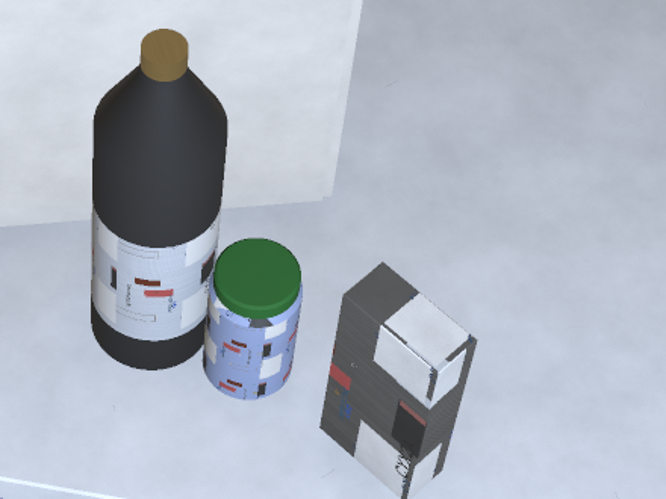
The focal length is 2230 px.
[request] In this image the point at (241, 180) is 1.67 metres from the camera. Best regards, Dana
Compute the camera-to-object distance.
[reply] Measured from the camera, the point at (241, 180) is 1.67 metres away.
